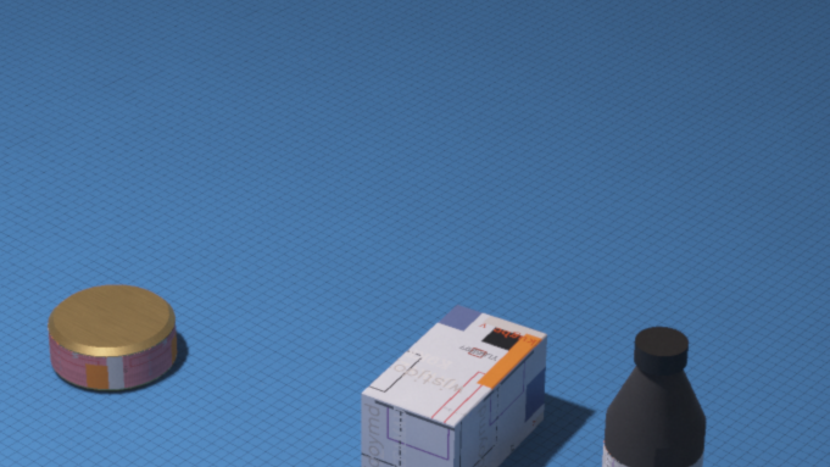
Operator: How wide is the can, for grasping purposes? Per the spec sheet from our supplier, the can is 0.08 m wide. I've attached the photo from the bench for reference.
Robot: 0.08 m
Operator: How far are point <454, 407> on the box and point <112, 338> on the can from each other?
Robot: 0.24 m
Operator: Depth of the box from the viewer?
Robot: 1.49 m.
